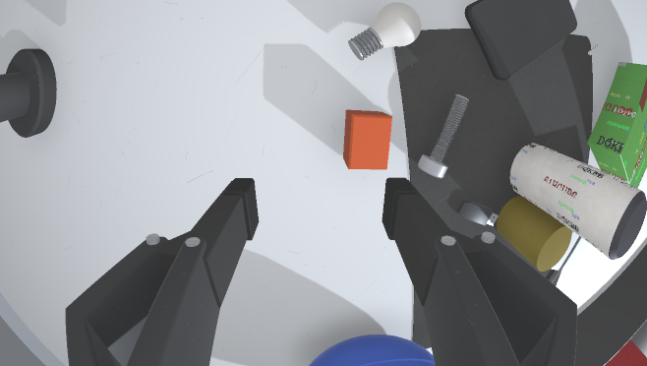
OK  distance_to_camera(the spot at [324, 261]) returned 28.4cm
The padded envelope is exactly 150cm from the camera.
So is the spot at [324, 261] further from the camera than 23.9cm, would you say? yes
